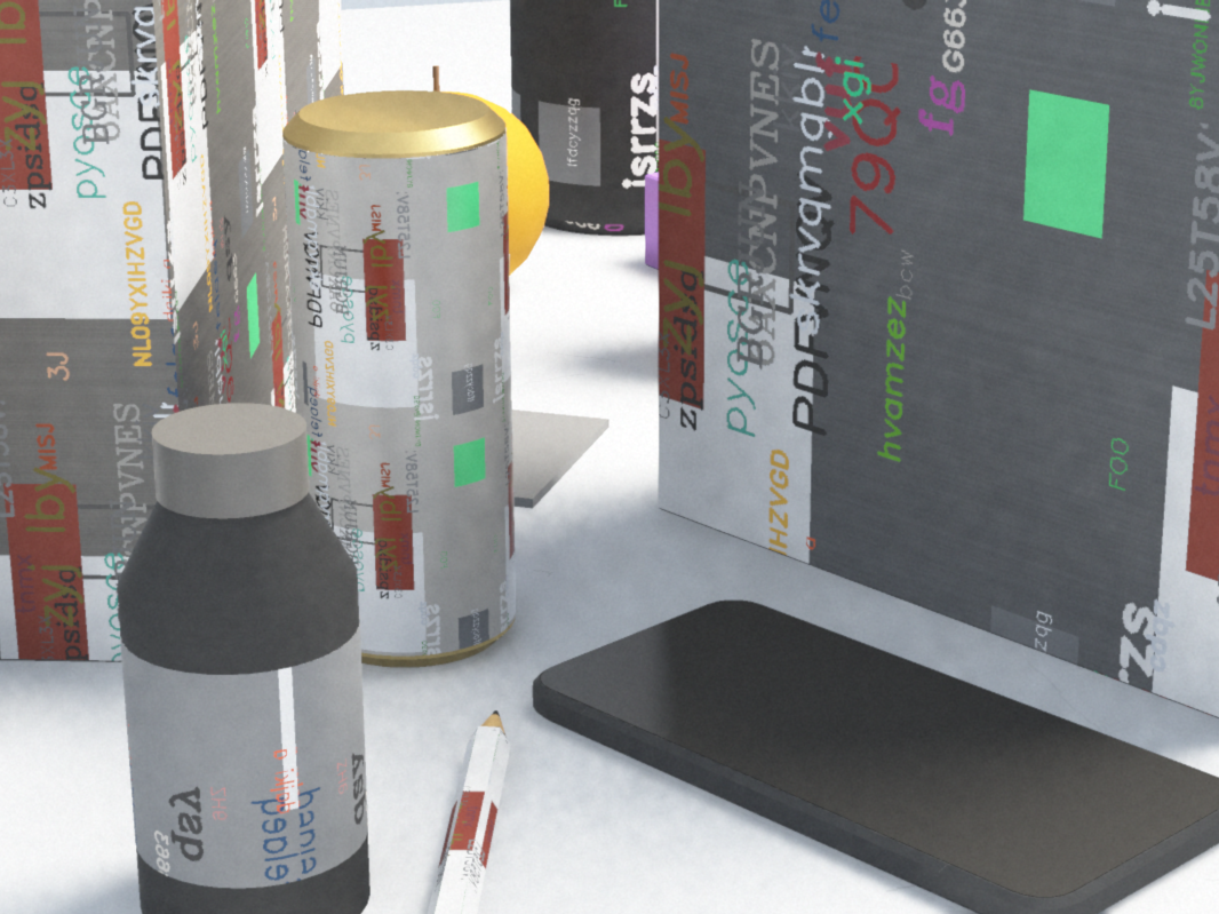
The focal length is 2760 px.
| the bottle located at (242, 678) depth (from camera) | 53 centimeters |
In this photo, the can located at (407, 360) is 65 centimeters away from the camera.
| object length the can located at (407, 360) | 14 centimeters |
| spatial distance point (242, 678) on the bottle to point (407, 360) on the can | 14 centimeters |
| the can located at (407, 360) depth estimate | 65 centimeters |
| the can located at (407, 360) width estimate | 5 centimeters |
